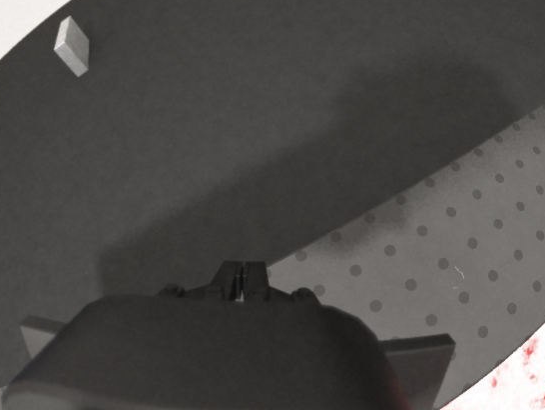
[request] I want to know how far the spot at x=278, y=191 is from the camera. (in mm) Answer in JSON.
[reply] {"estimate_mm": 985}
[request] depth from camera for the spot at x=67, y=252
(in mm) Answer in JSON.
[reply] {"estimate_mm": 1092}
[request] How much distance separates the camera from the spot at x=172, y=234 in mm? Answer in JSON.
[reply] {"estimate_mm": 1009}
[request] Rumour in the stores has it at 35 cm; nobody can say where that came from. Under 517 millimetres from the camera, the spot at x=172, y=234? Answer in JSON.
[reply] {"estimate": false}
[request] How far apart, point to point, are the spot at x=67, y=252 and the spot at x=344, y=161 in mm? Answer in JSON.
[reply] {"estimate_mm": 1107}
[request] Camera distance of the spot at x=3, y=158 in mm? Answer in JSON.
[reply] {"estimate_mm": 1575}
